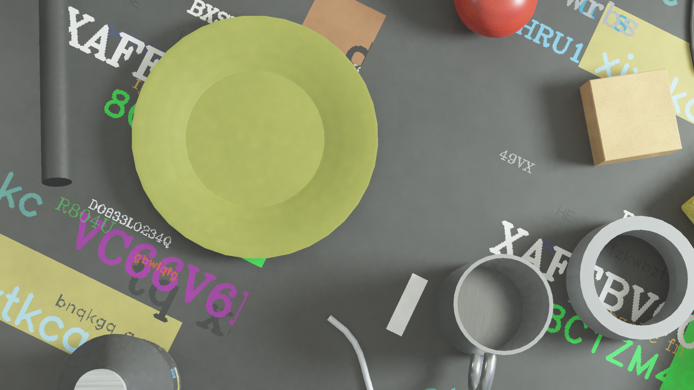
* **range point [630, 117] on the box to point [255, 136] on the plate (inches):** 12
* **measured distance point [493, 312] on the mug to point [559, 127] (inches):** 6.5
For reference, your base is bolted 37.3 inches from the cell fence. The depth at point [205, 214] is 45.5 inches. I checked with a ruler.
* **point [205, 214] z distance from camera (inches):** 45.5
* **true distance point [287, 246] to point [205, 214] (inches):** 2.8
